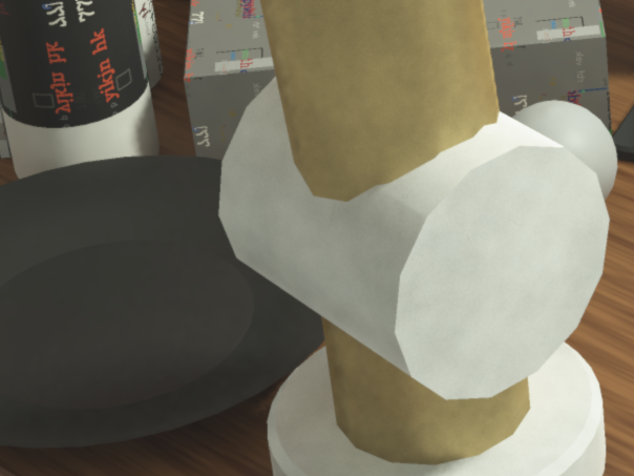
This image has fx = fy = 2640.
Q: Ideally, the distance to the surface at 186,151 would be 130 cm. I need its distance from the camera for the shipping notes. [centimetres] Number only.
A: 137.1
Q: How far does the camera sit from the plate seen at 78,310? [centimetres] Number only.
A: 125.3
